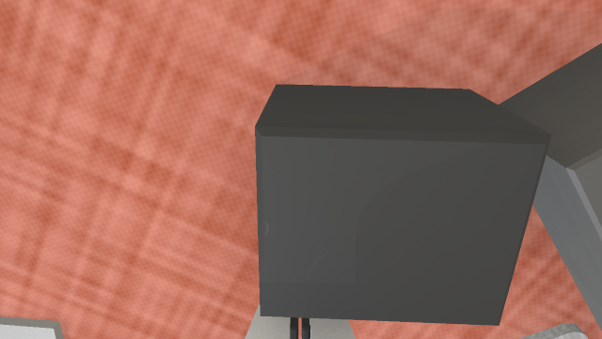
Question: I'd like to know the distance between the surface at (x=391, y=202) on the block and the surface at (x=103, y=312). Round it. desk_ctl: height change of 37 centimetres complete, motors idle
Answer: 11 centimetres

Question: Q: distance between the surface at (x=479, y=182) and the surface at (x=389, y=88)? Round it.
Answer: 4 centimetres

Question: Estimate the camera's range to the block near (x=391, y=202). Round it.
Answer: 7 centimetres

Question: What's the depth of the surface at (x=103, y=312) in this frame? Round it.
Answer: 13 centimetres

